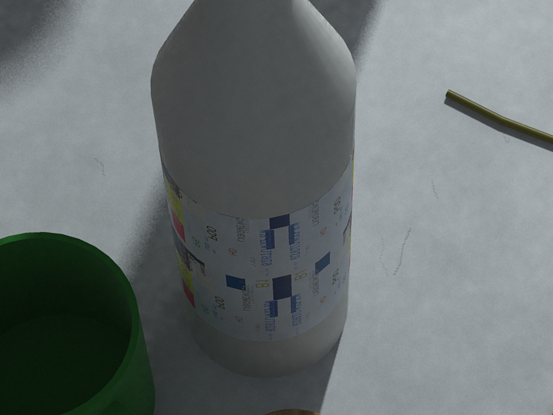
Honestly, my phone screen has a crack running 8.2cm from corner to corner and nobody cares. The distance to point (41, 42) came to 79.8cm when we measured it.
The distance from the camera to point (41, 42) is 79.8cm.
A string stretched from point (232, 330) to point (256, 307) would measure 2.8cm.
